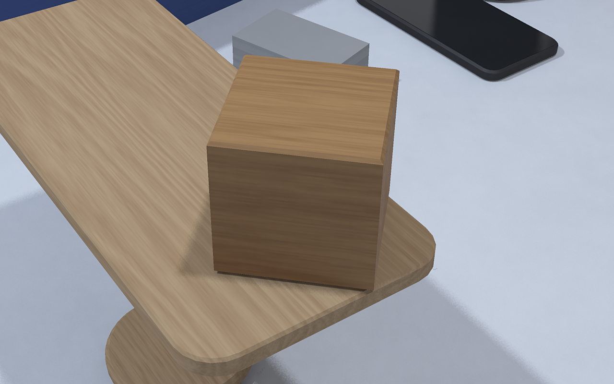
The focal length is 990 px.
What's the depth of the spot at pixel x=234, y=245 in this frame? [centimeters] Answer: 30.9 cm
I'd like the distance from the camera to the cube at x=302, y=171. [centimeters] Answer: 28.6 cm
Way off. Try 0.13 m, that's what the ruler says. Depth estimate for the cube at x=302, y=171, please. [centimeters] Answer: 13 cm
